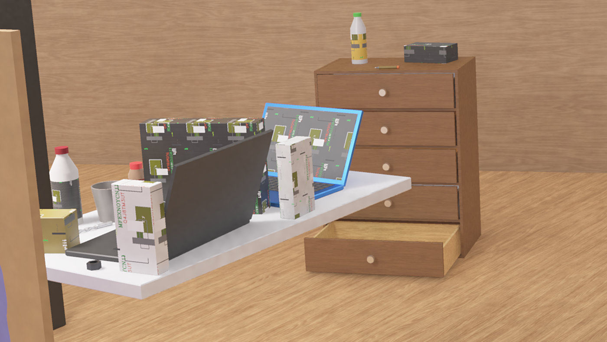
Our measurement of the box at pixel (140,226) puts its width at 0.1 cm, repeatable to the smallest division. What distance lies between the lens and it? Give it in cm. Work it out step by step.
0.1 cm can't be right, so I'll go by the picture.
Real size ~ 10.0 cm
Edge pixels: (116, 229), (165, 225)
Size in the image = sqrt((165 - 116)**2 + (229 - 225)**2) = 49 px
Focal length ~ 1300 px
Distance from the camera = focal length * real size / size in the image = 1300 * 10.0 / 49 = 265.3 cm
